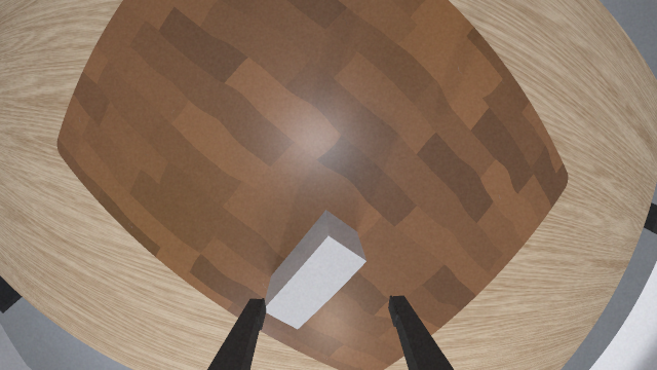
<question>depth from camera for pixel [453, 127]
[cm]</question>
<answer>18 cm.</answer>
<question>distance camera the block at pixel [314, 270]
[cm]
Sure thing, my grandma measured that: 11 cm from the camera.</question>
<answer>11 cm.</answer>
